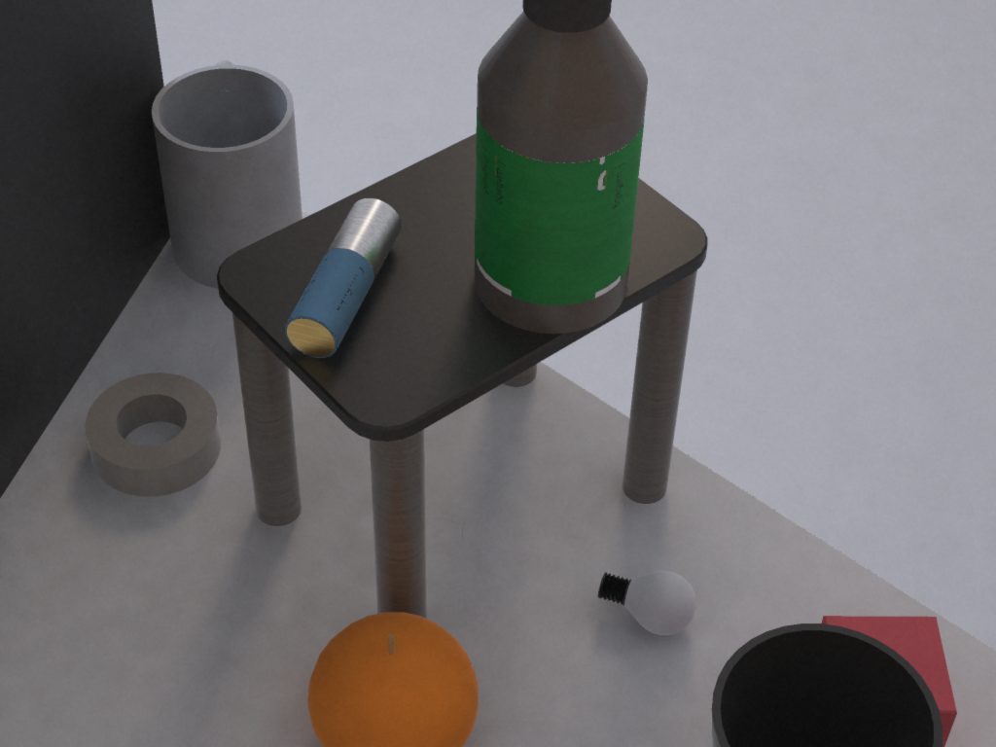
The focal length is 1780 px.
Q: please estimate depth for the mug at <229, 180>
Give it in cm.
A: Seen from the camera, the mug at <229, 180> lies at a depth of 85.1 cm.
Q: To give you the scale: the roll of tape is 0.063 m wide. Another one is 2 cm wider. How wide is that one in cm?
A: It works out to 8.3 cm.
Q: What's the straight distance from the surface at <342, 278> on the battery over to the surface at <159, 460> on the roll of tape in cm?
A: In the real scene, the surface at <342, 278> on the battery and the surface at <159, 460> on the roll of tape are separated by 19.4 cm, point to point.
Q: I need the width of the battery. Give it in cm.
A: Edge to edge, the battery spans 2.2 cm.
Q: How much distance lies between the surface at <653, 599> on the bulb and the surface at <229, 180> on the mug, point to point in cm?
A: In the real scene, the surface at <653, 599> on the bulb and the surface at <229, 180> on the mug are separated by 31.1 cm, point to point.
